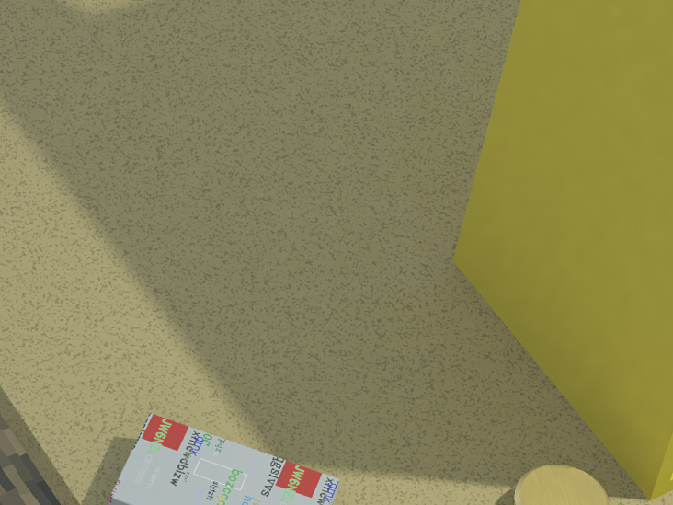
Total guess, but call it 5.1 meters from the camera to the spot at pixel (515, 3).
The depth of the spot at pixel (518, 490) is 3.55 meters.
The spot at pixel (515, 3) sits 4.02 meters from the camera.
